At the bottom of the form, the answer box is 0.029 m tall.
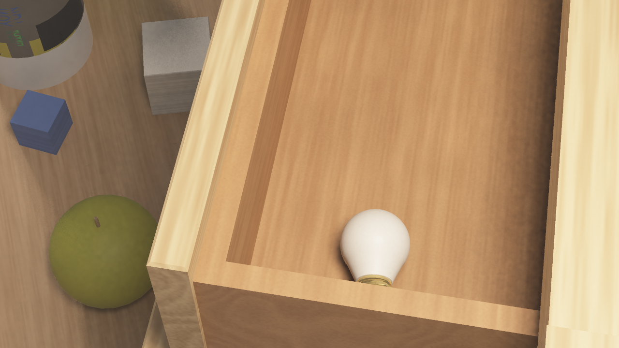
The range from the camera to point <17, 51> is 0.796 m.
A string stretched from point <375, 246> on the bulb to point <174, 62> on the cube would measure 0.462 m.
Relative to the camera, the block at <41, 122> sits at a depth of 0.784 m.
